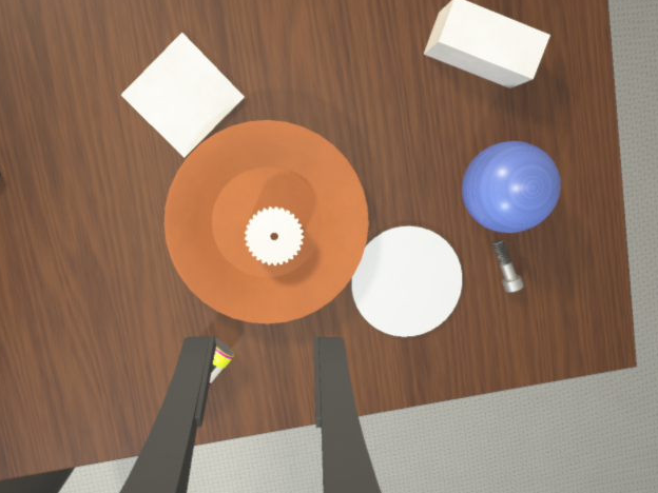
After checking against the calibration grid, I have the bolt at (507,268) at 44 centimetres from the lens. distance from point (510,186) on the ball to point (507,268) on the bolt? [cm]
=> It comes to 9.1 centimetres.
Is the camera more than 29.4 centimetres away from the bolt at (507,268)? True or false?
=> True.
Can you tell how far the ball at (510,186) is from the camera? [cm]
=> It's 37.5 centimetres away.
